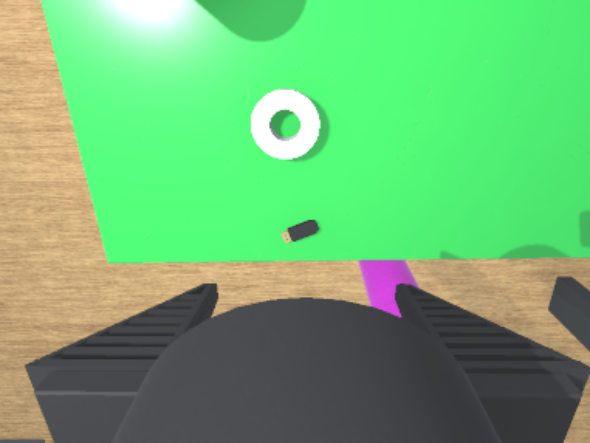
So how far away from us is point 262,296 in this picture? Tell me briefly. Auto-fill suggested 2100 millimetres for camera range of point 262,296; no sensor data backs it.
The distance from the camera to point 262,296 is 1523 millimetres.

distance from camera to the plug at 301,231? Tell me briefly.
The distance from the camera to the plug at 301,231 is 400 millimetres.

